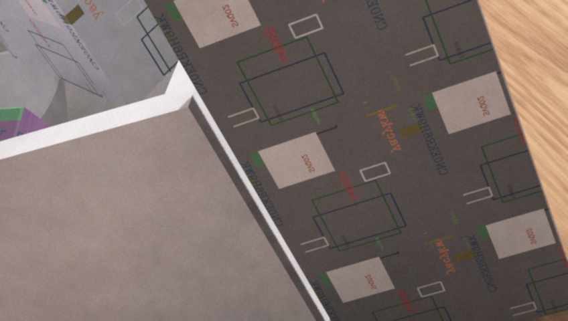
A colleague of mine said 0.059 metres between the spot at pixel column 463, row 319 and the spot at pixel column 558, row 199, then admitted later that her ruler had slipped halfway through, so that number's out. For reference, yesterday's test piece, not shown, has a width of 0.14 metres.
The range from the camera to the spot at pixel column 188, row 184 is 0.322 metres.
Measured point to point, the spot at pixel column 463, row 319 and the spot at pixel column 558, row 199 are 0.073 metres apart.
